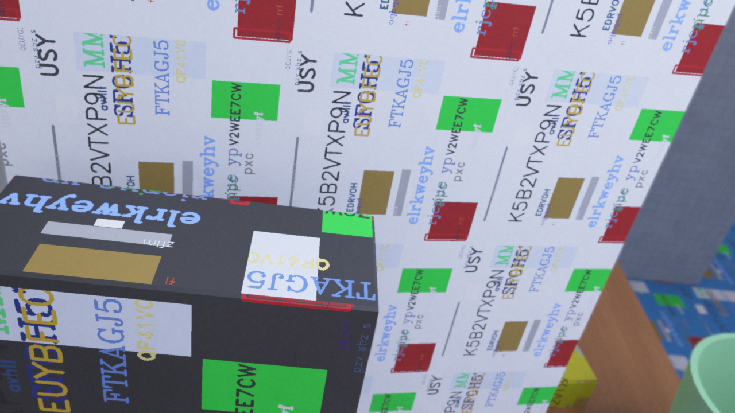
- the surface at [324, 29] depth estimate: 168 mm.
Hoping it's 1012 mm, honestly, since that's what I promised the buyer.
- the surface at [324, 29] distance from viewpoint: 168 mm.
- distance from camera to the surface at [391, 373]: 250 mm.
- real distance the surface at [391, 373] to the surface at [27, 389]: 131 mm.
